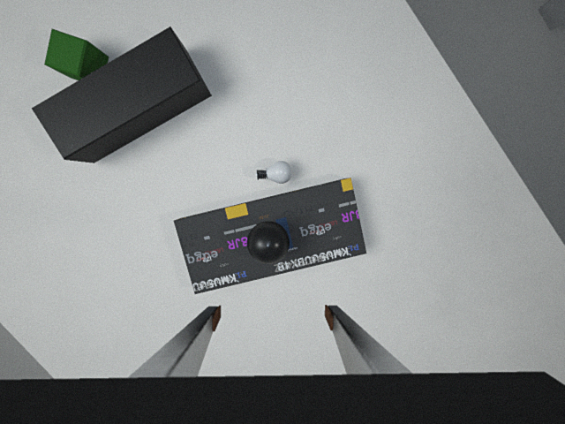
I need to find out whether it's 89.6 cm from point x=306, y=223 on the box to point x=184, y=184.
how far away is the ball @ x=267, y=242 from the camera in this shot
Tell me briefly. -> Roughly 23.4 cm.
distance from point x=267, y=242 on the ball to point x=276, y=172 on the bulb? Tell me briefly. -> 7.7 cm or so.
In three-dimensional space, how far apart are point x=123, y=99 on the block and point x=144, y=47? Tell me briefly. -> Close to 5.1 cm.
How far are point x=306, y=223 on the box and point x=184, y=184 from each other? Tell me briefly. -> My estimate is 14.6 cm.
